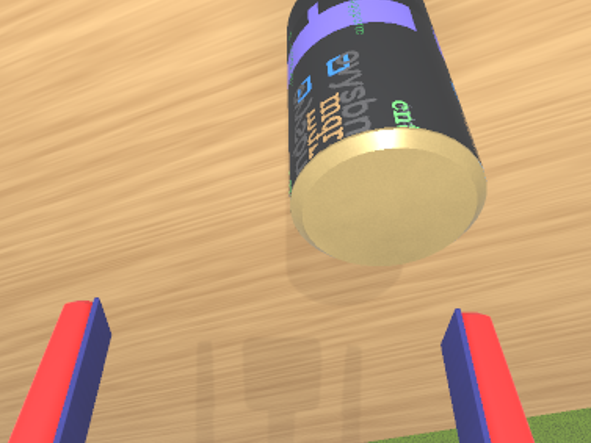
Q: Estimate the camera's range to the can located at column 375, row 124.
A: 7.2 inches
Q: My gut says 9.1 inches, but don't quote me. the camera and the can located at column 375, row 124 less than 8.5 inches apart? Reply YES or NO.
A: YES
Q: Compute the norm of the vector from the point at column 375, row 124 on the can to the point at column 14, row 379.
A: 19.1 inches
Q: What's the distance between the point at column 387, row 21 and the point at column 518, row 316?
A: 12.6 inches
